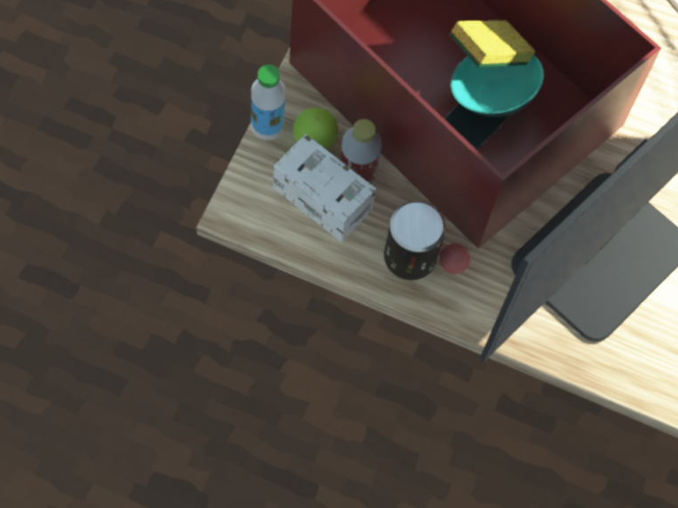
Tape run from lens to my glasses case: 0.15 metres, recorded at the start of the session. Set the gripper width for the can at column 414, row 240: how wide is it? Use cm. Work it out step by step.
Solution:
Depth: about 193.2 cm
Opposite edges: (387, 234), (439, 247)
Apparent size = sqrt((439 - 387)^2 + (247 - 234)^2) = 54 px
Focal length: about 1450 px
Real size = depth * apparent size / focal length = 193.2 * 54 / 1450 = 7.2 cm
